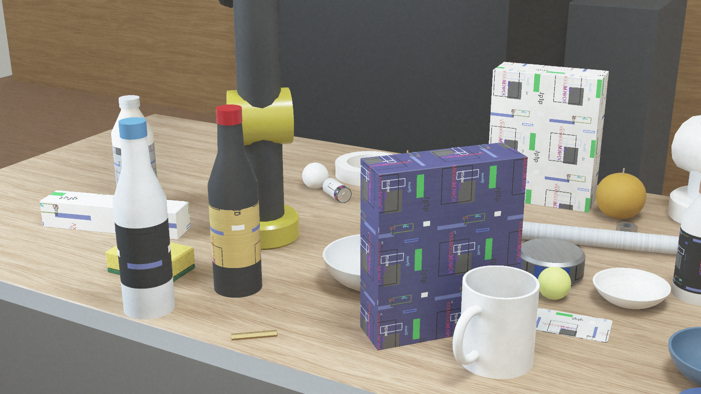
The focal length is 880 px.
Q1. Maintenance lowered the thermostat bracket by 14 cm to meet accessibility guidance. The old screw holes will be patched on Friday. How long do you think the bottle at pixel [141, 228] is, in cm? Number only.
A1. 23.6

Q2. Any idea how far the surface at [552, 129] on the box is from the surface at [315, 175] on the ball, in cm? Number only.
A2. 37.5

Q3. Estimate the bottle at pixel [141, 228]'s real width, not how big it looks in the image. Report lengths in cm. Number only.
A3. 5.8

